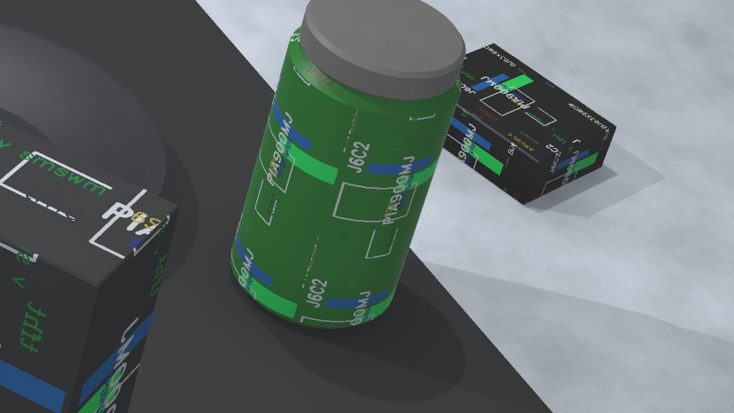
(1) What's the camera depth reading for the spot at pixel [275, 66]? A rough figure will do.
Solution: Its depth is about 1.21 m.
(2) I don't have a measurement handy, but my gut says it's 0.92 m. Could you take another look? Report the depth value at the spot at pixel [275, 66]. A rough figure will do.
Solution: Roughly 1.21 m.
